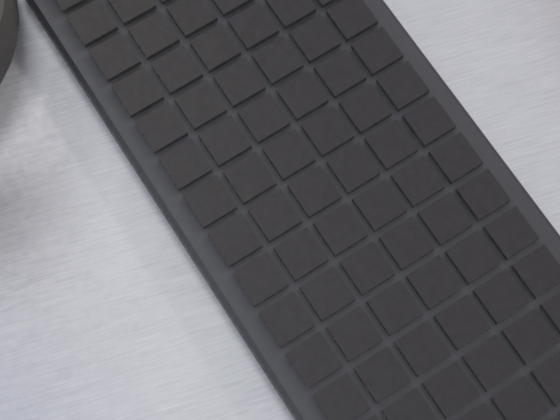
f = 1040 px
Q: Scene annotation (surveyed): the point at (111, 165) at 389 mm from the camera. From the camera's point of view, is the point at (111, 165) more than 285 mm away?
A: Yes
